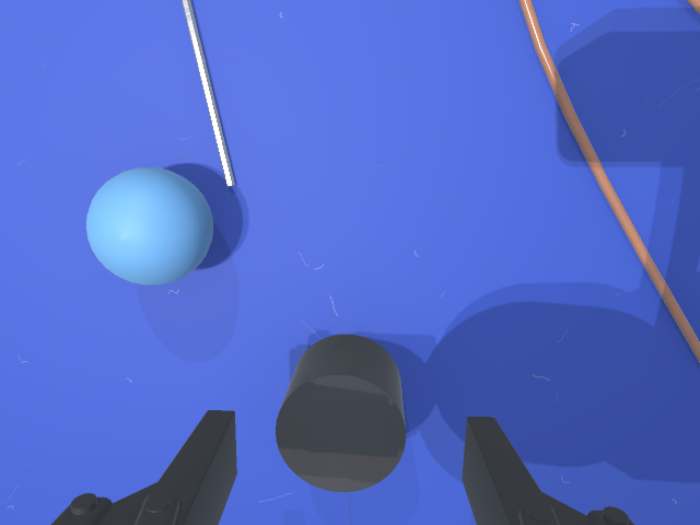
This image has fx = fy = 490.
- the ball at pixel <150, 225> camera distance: 147 mm
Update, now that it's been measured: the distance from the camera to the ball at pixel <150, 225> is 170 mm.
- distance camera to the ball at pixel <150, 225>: 170 mm
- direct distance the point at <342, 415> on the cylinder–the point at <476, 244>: 90 mm
